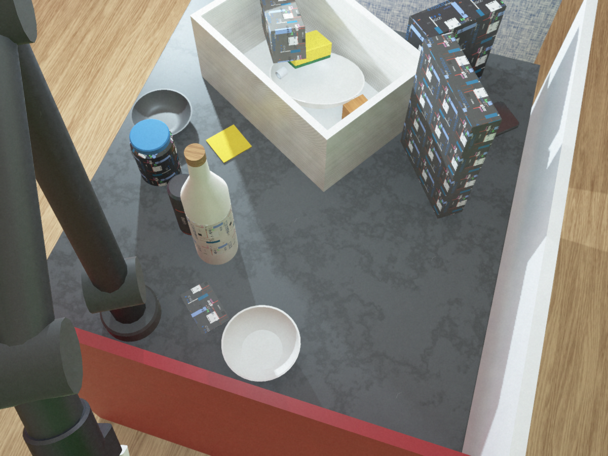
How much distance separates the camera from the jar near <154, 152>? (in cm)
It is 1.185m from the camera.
118.5
